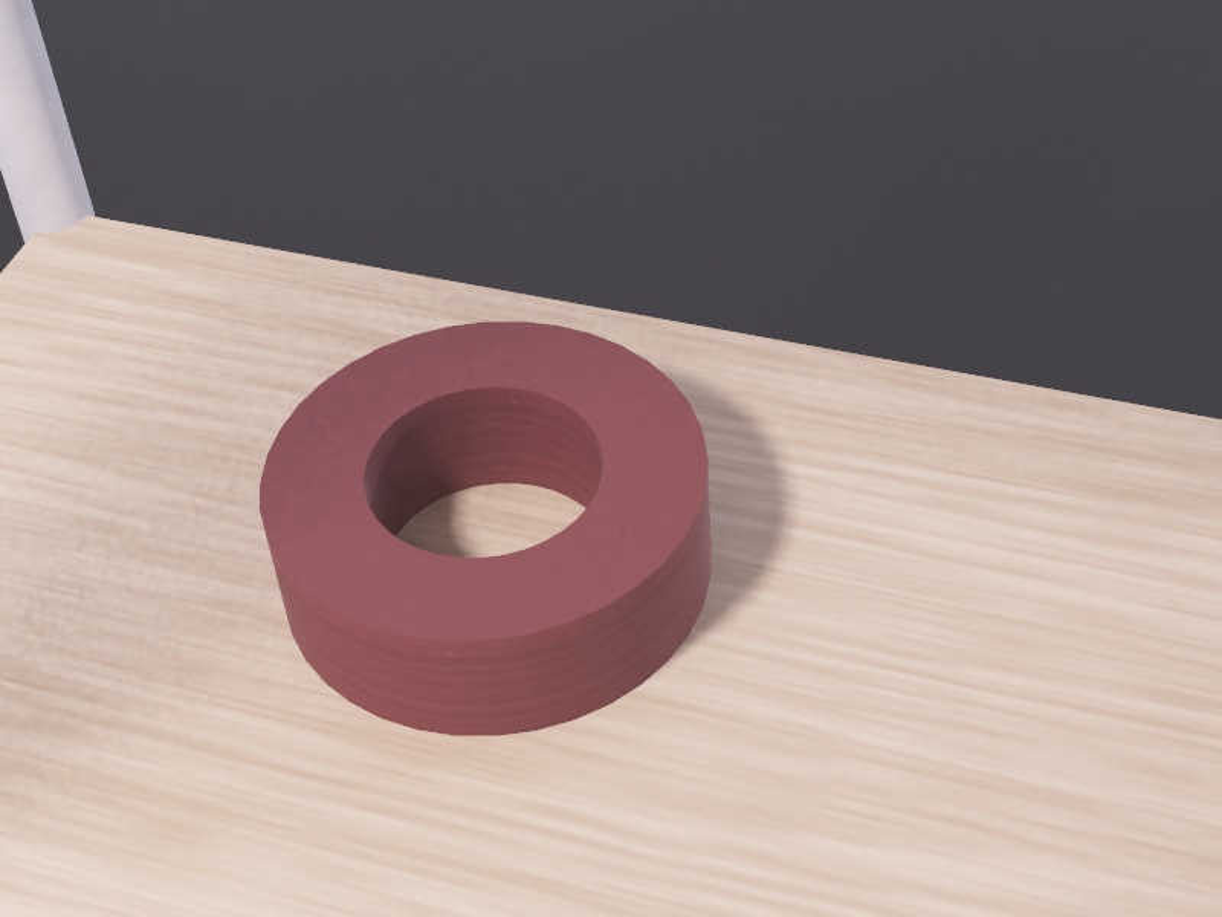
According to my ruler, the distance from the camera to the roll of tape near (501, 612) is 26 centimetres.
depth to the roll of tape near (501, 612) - 26 centimetres
